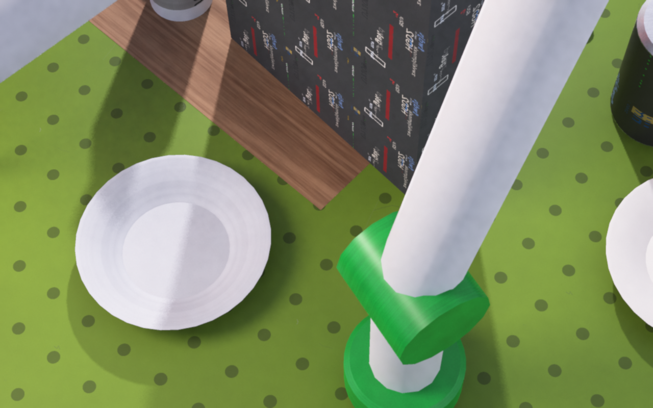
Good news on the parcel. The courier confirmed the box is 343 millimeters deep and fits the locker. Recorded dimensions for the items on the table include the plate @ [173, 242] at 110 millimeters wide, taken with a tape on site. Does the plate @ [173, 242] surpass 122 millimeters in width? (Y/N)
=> N.
